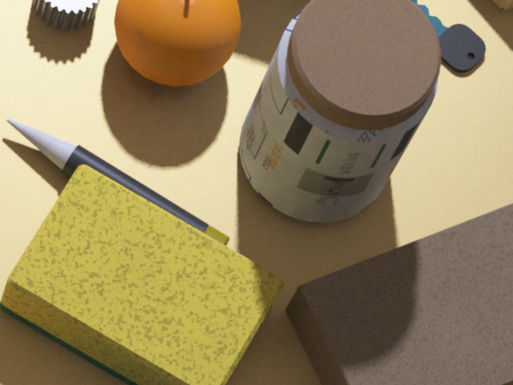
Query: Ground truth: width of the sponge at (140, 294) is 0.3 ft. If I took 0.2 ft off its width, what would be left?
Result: 0.1 ft
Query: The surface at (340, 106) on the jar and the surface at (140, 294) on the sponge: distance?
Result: 0.5 ft
